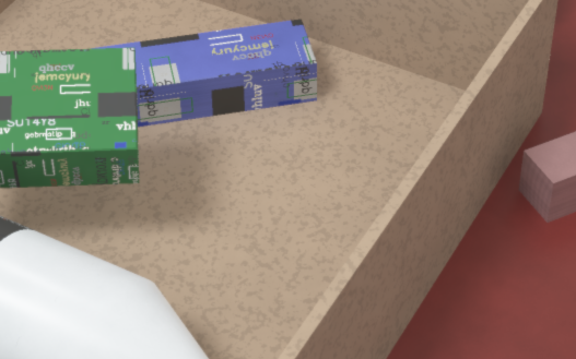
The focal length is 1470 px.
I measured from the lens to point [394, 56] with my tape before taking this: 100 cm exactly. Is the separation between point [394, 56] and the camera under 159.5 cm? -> Yes.
